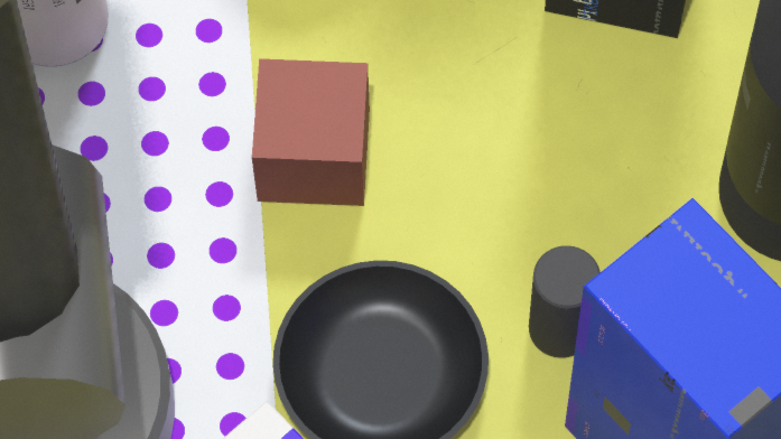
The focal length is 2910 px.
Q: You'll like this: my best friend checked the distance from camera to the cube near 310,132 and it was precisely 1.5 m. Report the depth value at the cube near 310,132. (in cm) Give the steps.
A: Depth = 150.0 cm (from the question)
No estimate is needed, so the answer is 150.0 cm.
